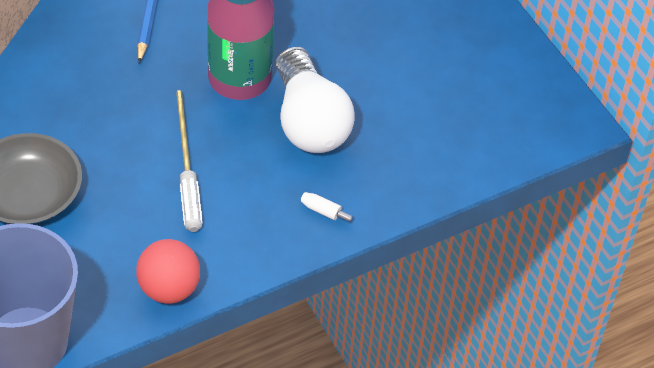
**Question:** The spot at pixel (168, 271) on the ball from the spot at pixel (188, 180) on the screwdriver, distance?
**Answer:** ~3.9 in

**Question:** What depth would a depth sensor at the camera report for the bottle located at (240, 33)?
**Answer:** ~48.1 in

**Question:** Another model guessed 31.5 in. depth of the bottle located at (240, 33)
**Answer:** ~48.1 in

